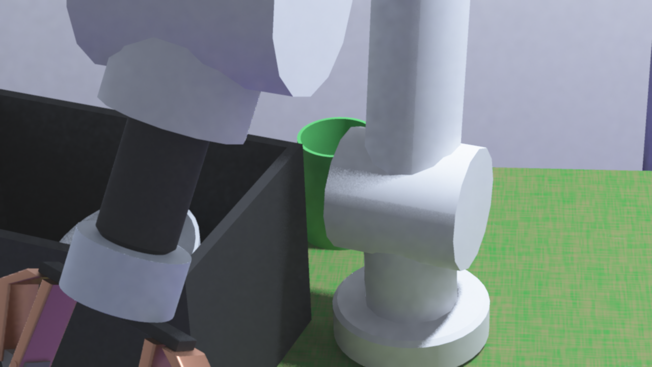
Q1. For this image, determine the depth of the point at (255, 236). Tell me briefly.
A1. Looks like 1.22 m.

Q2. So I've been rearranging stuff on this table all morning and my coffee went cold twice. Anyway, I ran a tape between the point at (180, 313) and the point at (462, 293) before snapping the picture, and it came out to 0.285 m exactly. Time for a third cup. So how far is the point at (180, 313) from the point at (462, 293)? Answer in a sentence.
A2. The answer is 0.285 m.

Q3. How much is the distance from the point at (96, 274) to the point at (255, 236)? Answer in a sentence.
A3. I get 0.449 m.

